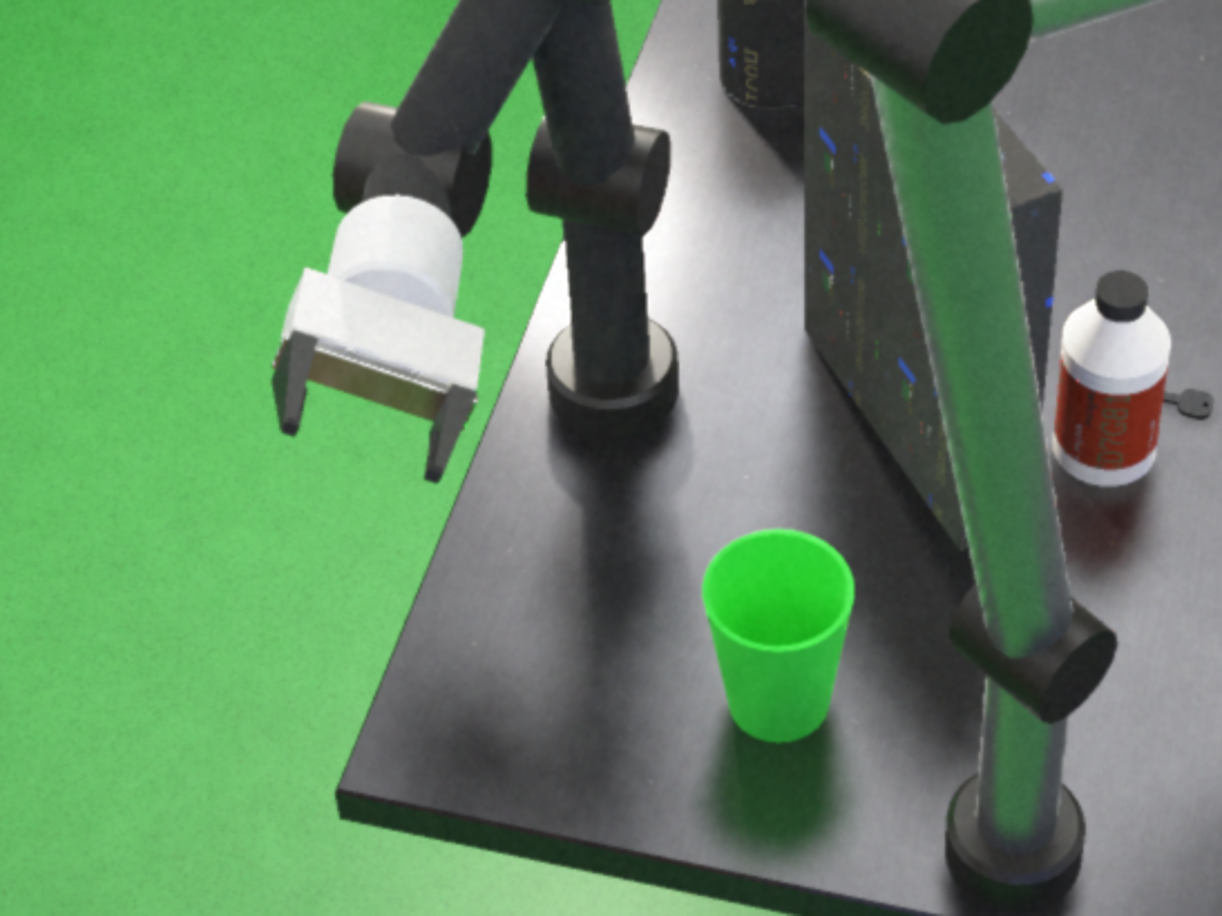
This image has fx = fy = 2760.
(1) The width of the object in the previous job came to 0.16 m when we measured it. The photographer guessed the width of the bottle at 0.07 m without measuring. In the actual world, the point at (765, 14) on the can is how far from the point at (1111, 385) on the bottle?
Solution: about 0.39 m
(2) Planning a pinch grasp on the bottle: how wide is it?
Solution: about 0.06 m
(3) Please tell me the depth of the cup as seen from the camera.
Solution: about 1.55 m
